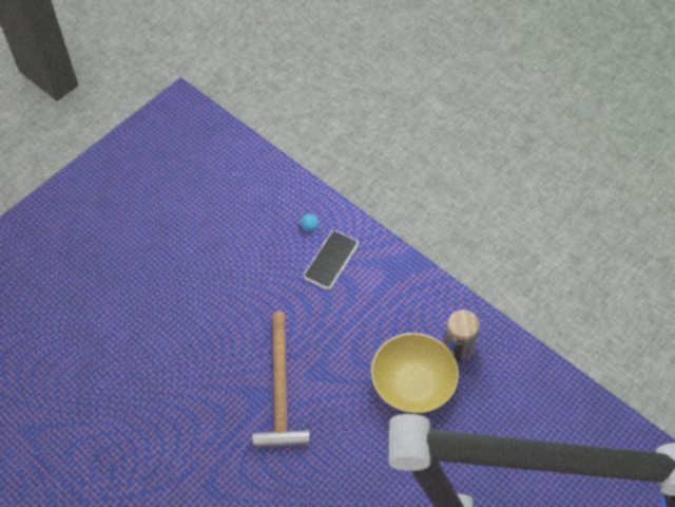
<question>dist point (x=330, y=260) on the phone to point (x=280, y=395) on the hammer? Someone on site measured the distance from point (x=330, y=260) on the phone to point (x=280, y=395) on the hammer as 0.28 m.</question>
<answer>0.28 m</answer>
